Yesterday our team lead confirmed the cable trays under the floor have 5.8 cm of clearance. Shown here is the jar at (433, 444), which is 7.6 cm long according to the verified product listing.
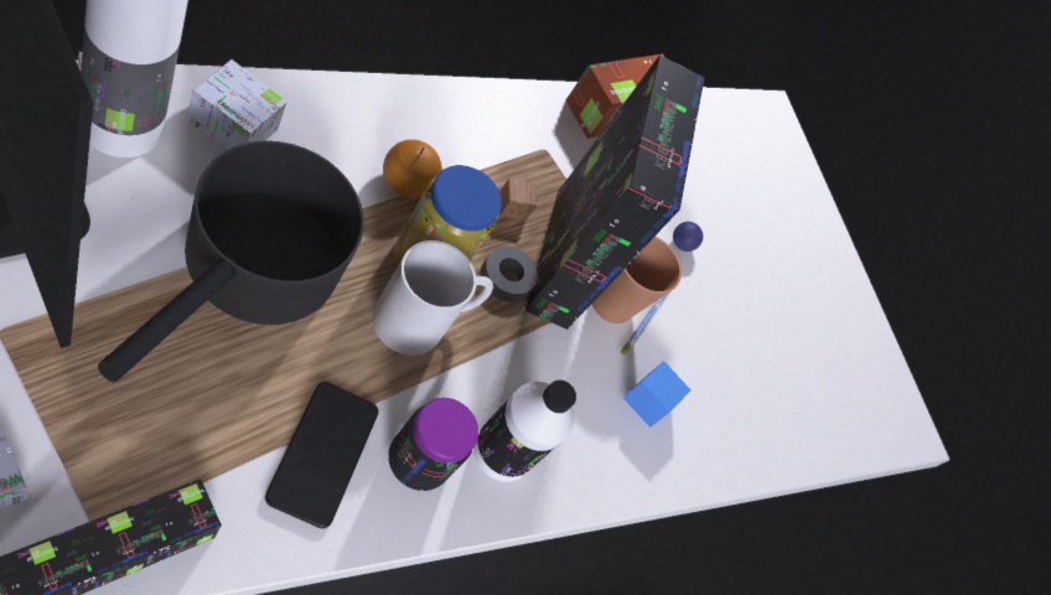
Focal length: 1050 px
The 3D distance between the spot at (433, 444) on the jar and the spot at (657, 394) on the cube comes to 22.5 cm.
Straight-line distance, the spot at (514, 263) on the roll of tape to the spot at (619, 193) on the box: 17.2 cm.
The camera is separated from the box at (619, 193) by 76.5 cm.
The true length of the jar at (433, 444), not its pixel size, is 7.6 cm.
